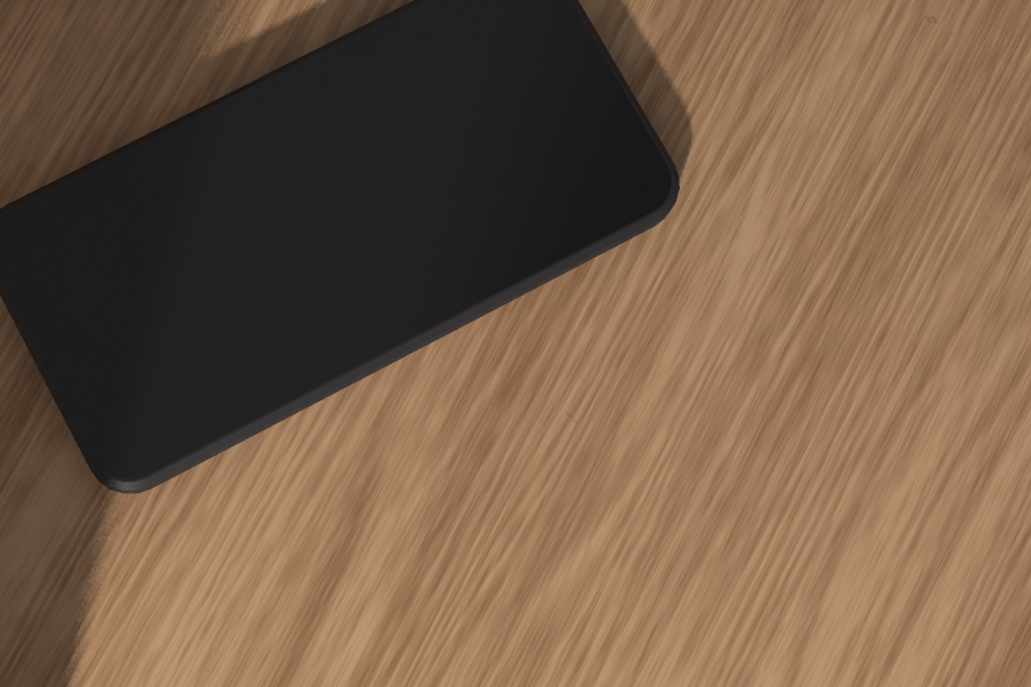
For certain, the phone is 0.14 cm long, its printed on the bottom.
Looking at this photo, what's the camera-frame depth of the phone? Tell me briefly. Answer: Roughly 0.542 m from the viewpoint.
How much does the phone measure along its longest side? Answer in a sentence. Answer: 0.14 cm can't be right. It looks like about 0.142 m.
